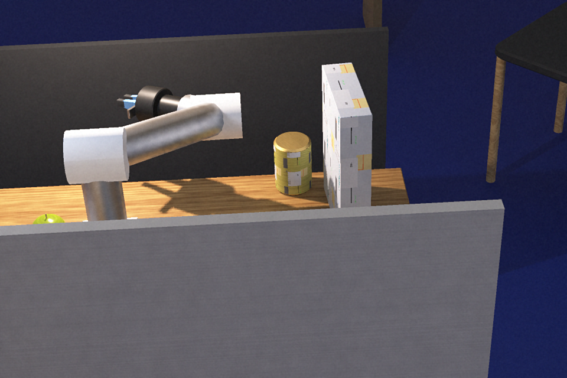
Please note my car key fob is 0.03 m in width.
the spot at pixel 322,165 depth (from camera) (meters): 2.67
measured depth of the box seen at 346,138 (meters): 1.96
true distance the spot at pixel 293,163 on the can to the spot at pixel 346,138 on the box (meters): 0.24
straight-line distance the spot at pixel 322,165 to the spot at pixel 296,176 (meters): 0.48
